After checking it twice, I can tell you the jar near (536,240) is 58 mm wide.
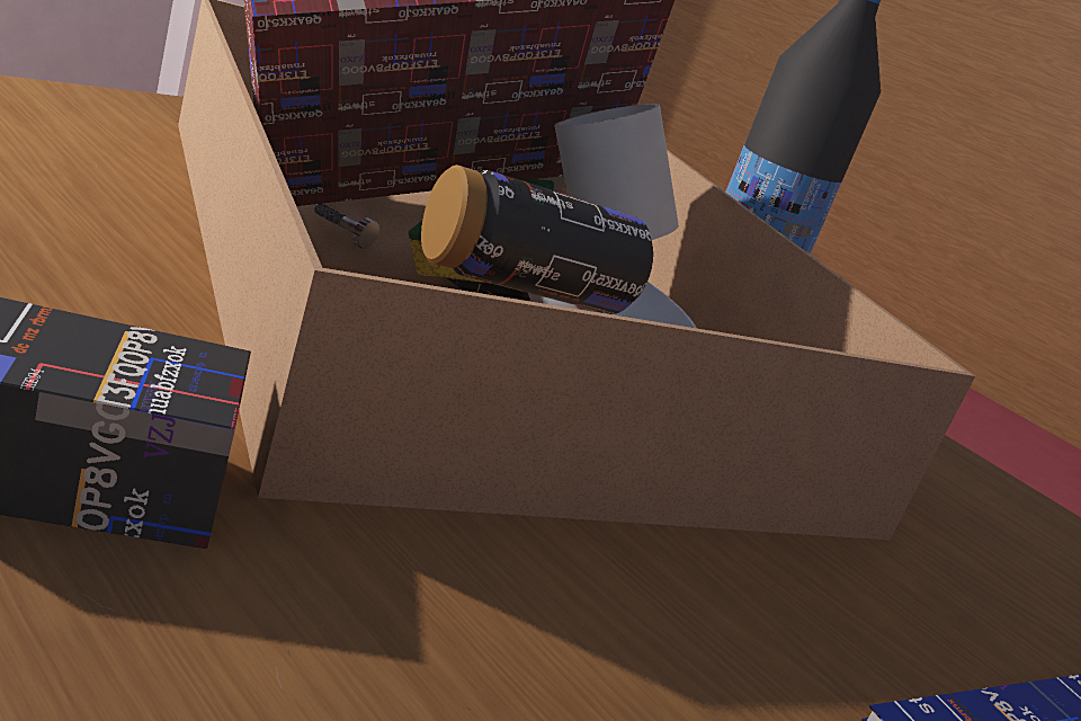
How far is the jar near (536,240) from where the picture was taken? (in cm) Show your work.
Real size ≈ 5.8 cm, as given
Opposite edges: (522, 289), (553, 190)
Size in the image = sqrt((553 - 522)^2 + (289 - 190)^2) = 104 px
Focal length ≈ 1100 px
Depth = focal length * real size / size in the image = 1100 * 5.8 / 104 = 61.3 cm
